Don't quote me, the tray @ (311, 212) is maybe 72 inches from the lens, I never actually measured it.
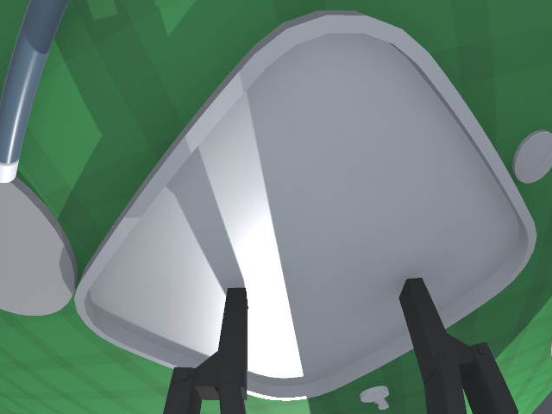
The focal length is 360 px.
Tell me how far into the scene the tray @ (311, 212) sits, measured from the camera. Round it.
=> Its depth is about 5 inches.
